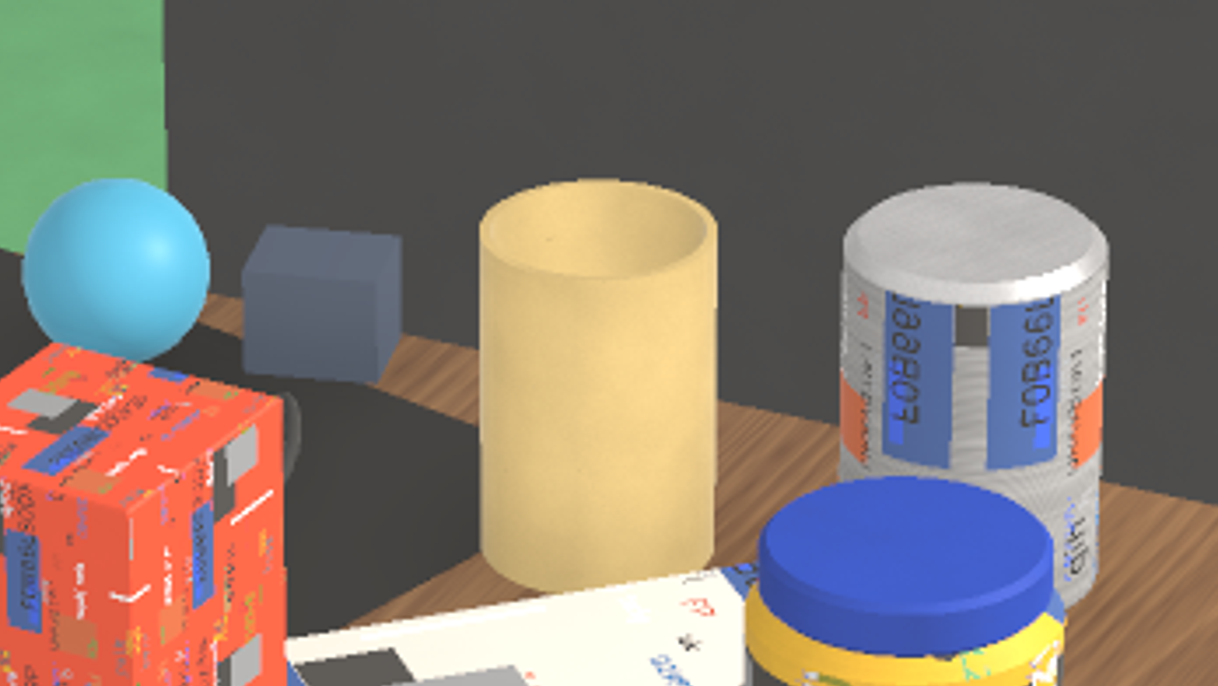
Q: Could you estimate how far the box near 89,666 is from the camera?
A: Maybe 1.9 m.
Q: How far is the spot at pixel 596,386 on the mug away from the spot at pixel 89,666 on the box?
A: About 0.34 m.
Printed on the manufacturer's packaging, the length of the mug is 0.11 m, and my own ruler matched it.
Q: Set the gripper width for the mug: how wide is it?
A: 0.06 m wide.
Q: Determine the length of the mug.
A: I'll go with the given 0.11 m.
